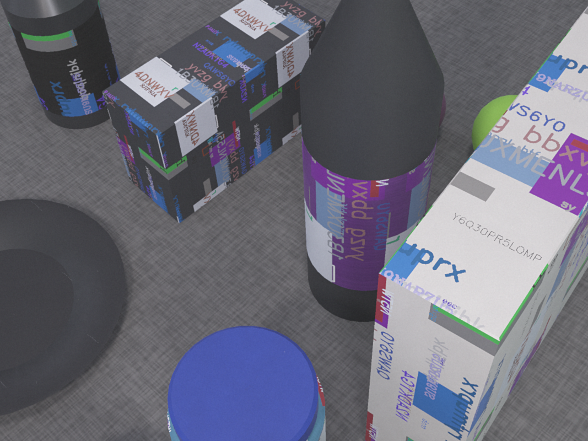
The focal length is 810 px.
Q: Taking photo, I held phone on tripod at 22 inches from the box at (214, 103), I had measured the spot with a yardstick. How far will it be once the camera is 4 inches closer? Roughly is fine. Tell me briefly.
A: That would be 18 inches.
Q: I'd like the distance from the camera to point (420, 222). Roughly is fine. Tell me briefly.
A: Depth: 14 inches.
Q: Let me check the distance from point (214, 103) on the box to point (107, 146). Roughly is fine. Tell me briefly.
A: Straight line: 6 inches.
